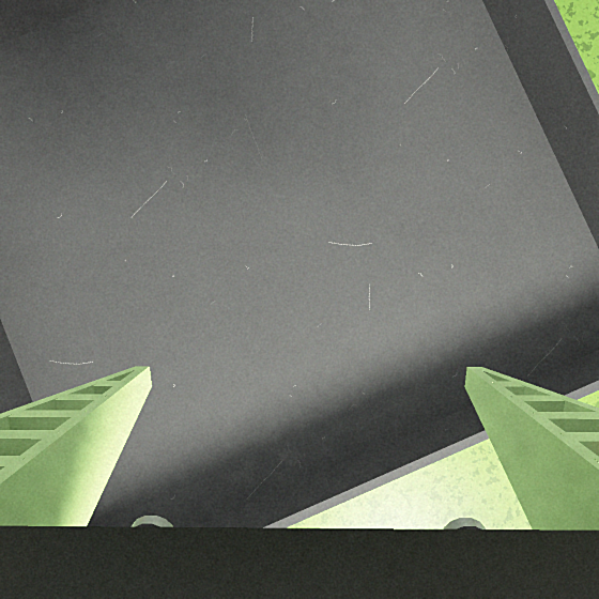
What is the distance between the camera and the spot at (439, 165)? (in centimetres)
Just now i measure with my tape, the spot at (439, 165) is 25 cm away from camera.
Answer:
25
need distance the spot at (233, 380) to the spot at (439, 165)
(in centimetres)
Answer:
16
